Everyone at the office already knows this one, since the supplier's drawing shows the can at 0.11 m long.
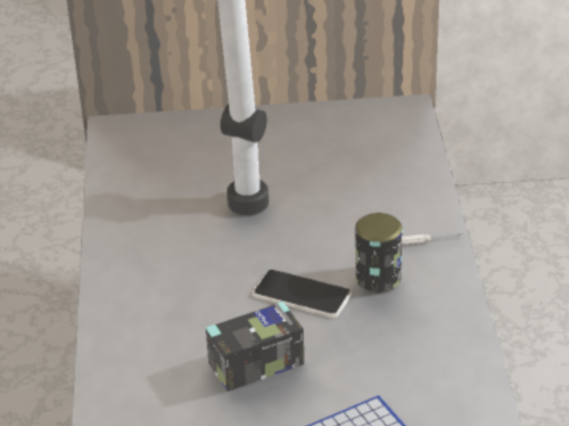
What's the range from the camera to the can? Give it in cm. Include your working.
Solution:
True size ≈ 11.0 cm (from the question)
Edge pixels: (378, 212), (378, 291)
Apparent size = 291 − 212 = 79 px
Focal length ≈ 1500 px
Depth = focal length × true size / apparent size = 1500 × 11.0 / 79 = 208.9 cm
